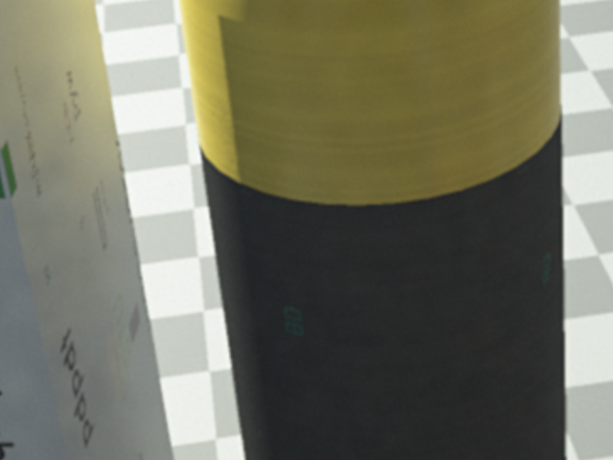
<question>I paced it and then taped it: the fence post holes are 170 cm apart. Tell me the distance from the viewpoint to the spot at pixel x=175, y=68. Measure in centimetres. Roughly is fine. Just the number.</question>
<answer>70</answer>
